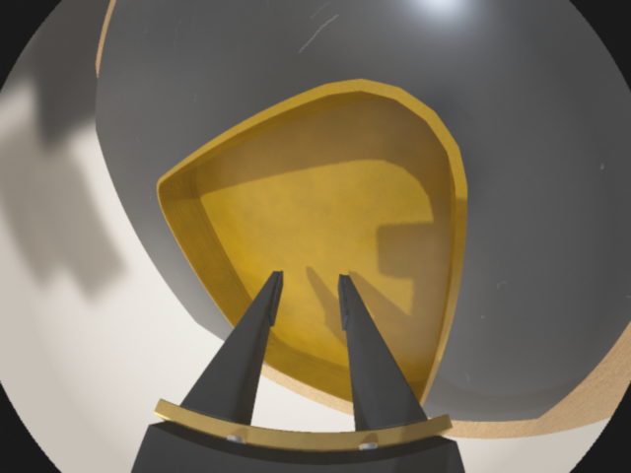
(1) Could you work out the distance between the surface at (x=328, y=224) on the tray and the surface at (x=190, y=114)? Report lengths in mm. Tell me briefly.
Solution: That's roughly 154 mm.
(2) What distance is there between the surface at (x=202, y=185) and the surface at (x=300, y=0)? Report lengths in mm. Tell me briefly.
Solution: Approximately 173 mm.
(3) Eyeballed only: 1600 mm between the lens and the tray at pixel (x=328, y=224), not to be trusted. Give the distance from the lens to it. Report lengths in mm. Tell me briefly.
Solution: Somewhere near 132 mm.
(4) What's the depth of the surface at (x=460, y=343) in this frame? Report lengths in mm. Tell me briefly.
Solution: Close to 128 mm.
